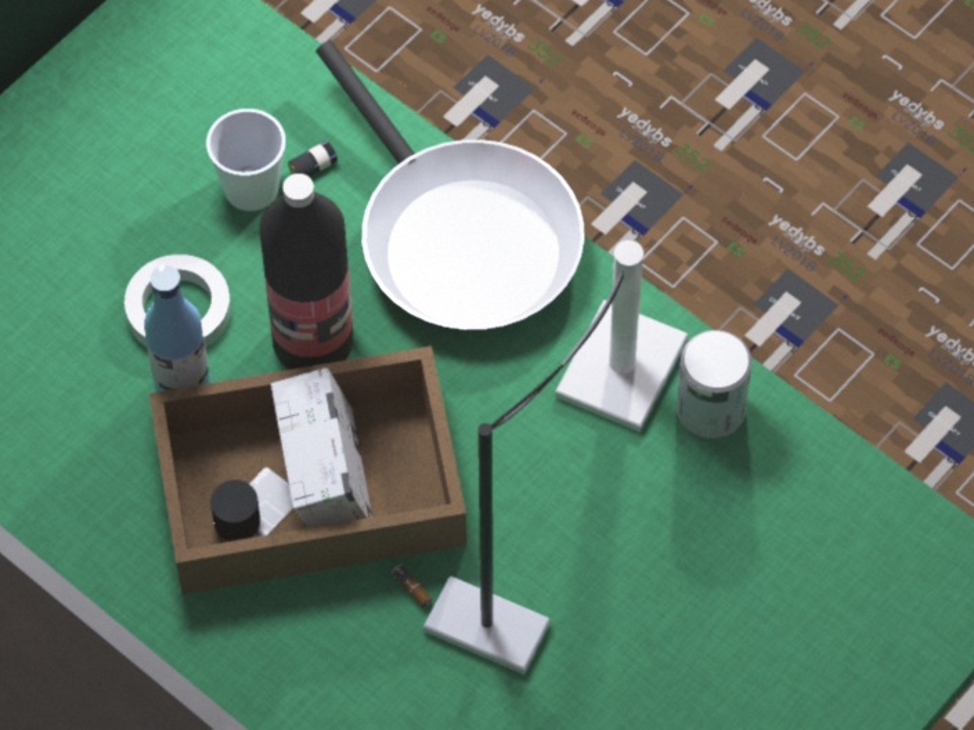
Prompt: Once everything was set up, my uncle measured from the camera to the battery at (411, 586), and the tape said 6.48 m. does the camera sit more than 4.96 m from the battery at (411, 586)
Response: Yes.

